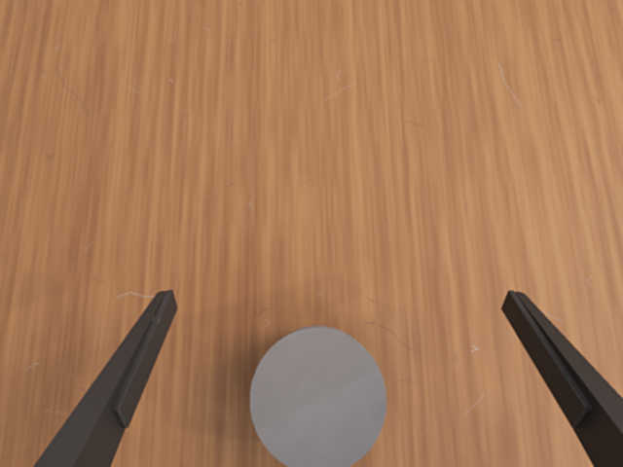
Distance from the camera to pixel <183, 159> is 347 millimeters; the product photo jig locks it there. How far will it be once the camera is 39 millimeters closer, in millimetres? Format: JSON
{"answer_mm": 308}
